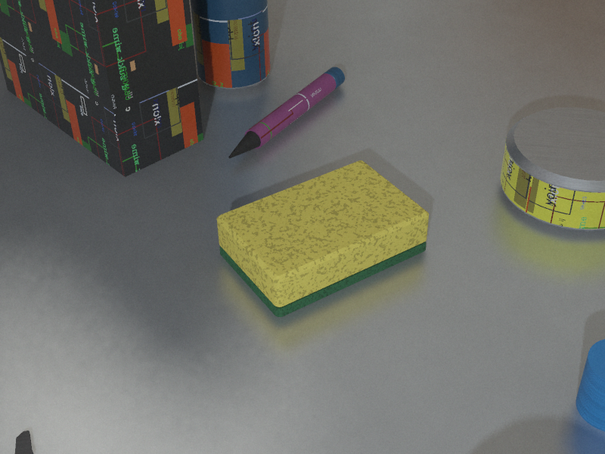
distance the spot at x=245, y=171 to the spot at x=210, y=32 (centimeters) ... 11
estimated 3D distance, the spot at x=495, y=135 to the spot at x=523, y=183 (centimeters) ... 9
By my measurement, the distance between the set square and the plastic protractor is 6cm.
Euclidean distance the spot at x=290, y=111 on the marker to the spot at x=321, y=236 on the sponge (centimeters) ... 15
